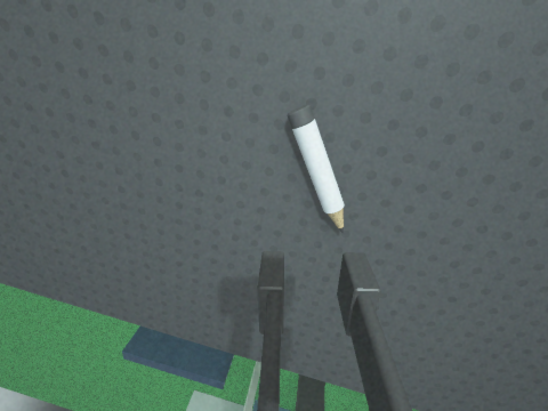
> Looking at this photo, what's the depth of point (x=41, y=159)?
242 millimetres
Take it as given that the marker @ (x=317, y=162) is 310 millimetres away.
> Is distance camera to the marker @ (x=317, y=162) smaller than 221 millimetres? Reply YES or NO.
NO
